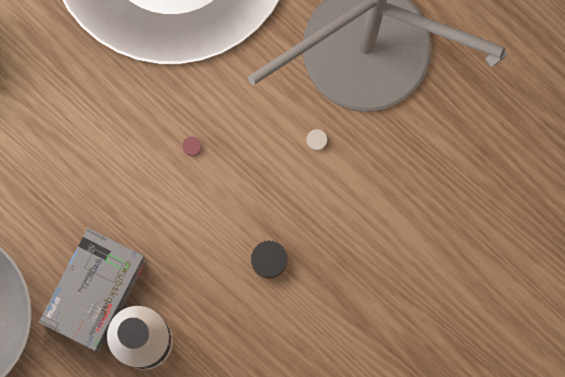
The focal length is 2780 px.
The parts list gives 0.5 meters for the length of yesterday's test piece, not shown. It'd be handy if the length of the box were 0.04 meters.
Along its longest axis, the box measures 0.11 meters.
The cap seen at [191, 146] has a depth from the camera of 2.89 meters.
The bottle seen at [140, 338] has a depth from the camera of 2.66 meters.
